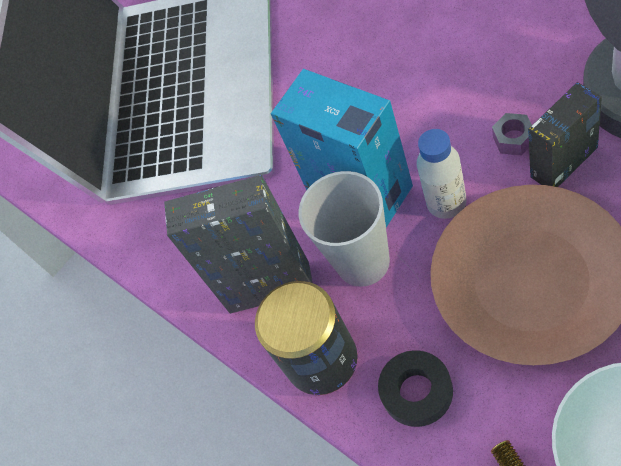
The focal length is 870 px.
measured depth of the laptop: 108 cm
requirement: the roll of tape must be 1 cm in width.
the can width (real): 7 cm
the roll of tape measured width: 7 cm
